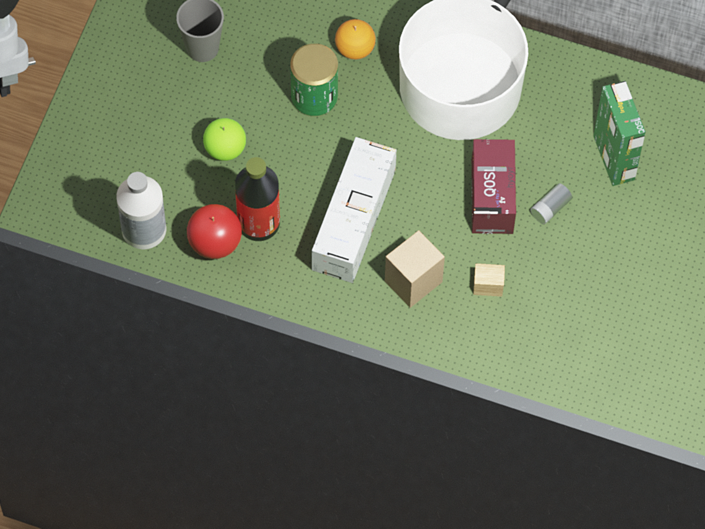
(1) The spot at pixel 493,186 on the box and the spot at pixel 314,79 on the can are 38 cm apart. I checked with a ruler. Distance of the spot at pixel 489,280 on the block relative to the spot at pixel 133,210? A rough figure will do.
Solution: 65 cm
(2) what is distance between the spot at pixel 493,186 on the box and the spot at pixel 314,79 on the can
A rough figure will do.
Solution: 38 cm
